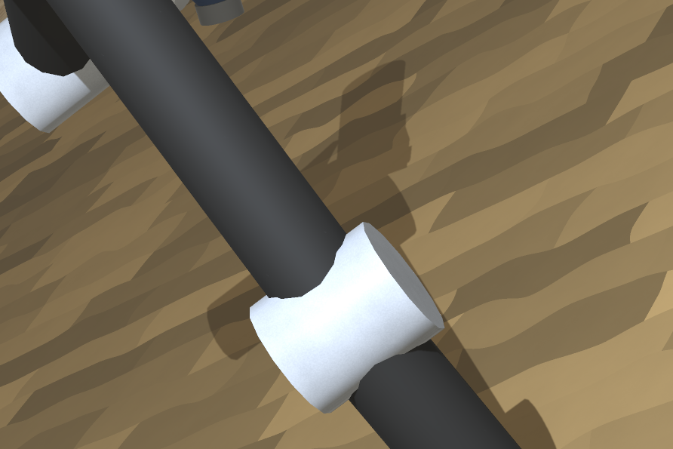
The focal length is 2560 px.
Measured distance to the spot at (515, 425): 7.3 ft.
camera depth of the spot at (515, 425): 7.3 ft
